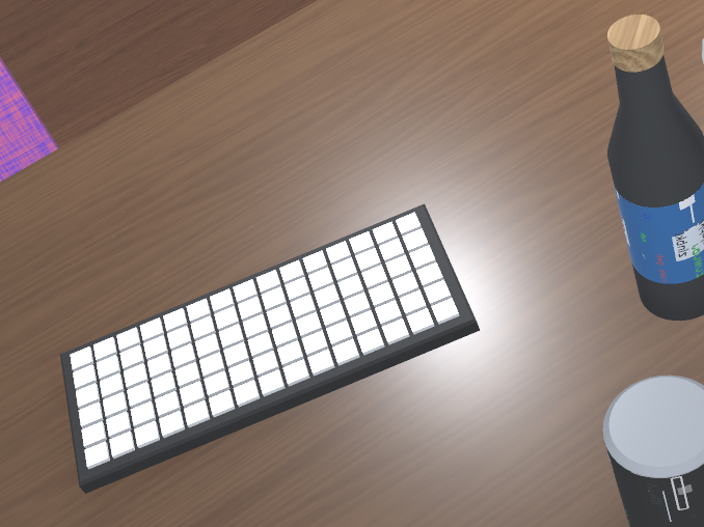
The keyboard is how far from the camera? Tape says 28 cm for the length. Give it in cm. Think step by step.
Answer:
Physical span = 28.0 cm, as given
Edges: (70, 424), (452, 266)
Span in the image = sqrt((452 - 70)^2 + (424 - 266)^2) = 413 px
Focal length: about 1370 px
Distance from the camera = focal length * physical span / span in the image = 1370 * 28.0 / 413 = 92.9 cm
